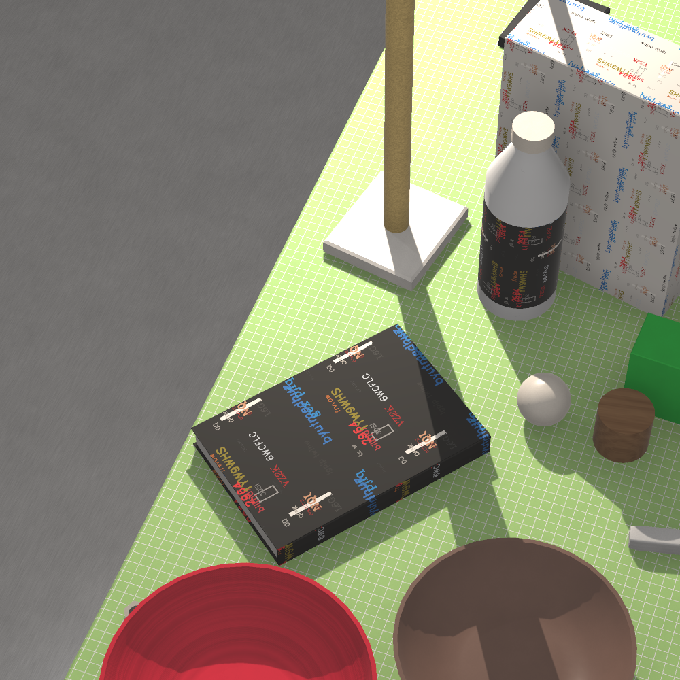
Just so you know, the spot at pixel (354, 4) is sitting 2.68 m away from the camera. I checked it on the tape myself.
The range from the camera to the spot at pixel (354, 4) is 2.68 m.
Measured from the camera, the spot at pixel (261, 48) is 2.62 m away.
